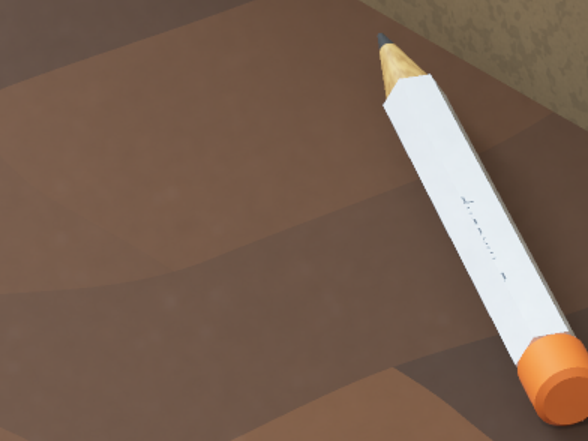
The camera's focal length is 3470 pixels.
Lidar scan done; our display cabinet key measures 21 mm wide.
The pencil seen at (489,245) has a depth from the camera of 525 mm.
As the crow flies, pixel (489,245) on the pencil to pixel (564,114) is 52 mm.
